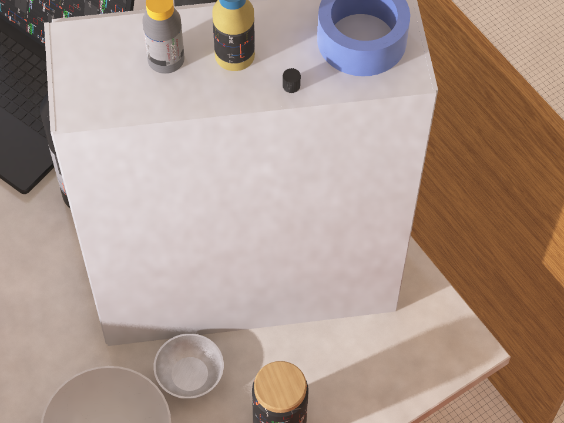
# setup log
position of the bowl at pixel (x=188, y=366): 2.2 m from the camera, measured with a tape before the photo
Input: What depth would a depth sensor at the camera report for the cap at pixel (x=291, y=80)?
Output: Approx. 1.68 m.
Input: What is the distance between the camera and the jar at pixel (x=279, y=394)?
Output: Approx. 2 m.
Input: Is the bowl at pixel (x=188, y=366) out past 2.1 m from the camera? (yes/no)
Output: Yes.
